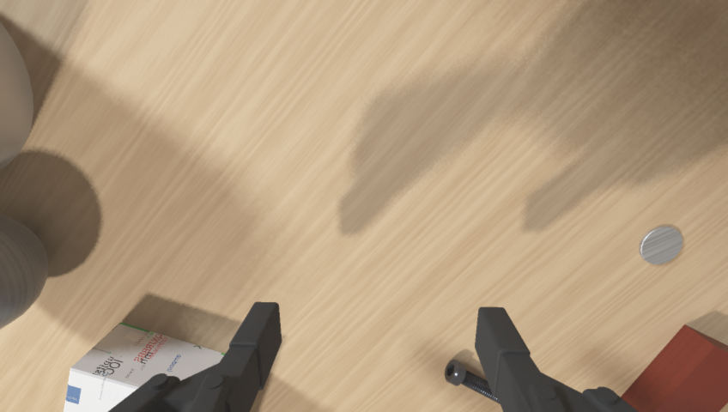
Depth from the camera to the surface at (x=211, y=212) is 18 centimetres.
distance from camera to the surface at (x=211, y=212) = 18 centimetres
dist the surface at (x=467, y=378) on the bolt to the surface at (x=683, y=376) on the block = 11 centimetres
